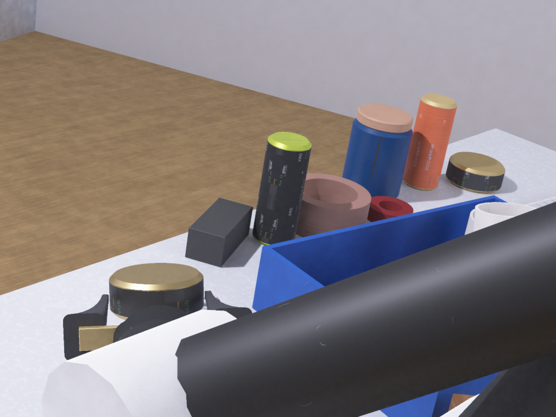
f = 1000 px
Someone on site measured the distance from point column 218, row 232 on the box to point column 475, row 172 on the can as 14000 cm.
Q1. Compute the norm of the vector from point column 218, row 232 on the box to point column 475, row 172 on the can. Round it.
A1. About 49 cm, going by the photo. Is 14000 cm a typo?

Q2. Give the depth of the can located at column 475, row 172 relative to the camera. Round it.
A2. Close to 147 cm.

